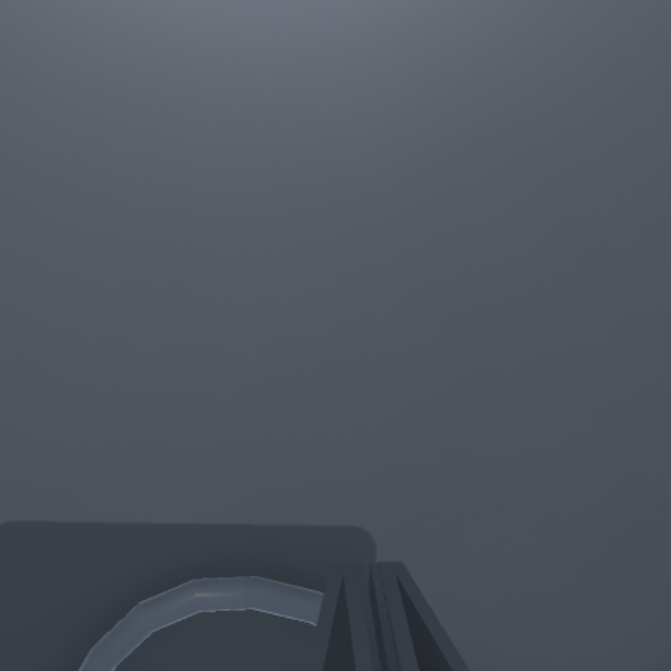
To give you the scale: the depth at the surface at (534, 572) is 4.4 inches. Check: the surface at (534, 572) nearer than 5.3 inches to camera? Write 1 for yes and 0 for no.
1

